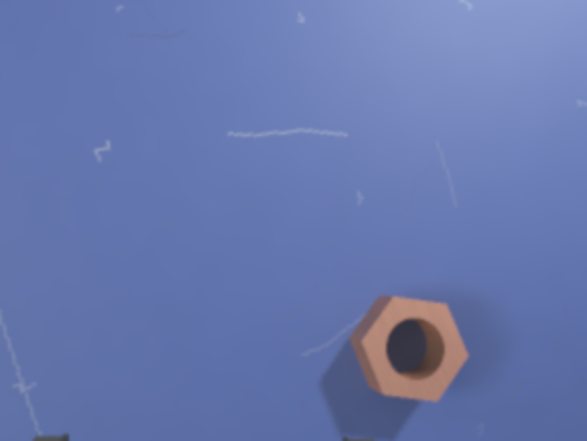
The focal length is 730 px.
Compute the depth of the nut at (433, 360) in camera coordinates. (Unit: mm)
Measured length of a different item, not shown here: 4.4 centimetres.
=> 260 millimetres
